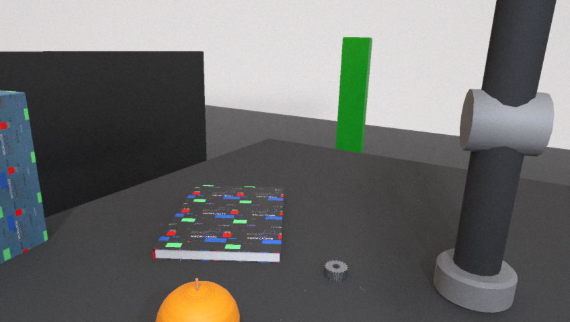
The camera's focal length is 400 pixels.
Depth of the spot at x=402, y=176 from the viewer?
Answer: 83 cm
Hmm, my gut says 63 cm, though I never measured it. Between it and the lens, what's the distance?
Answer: 83 cm
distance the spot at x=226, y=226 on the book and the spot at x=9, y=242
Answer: 25.9 cm
